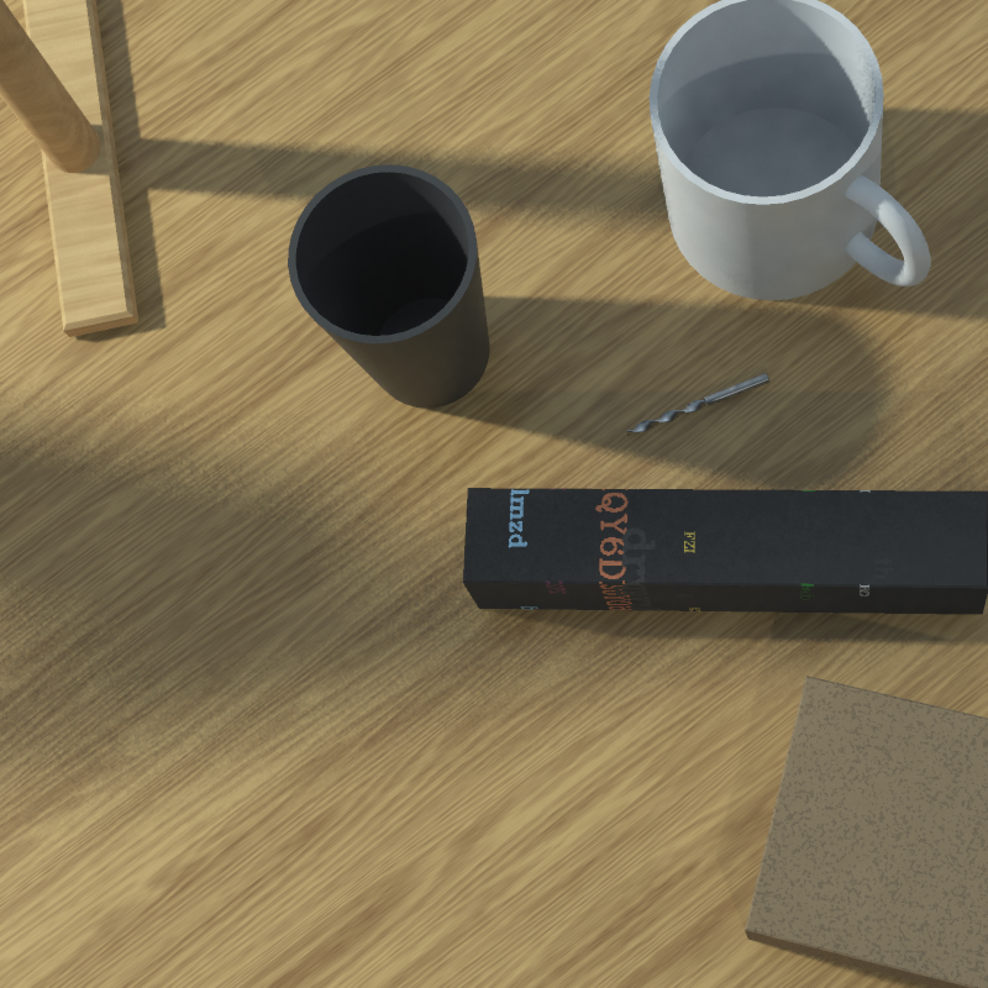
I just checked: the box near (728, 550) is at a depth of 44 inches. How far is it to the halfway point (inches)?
22
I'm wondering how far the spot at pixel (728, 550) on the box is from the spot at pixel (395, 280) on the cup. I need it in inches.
8.8
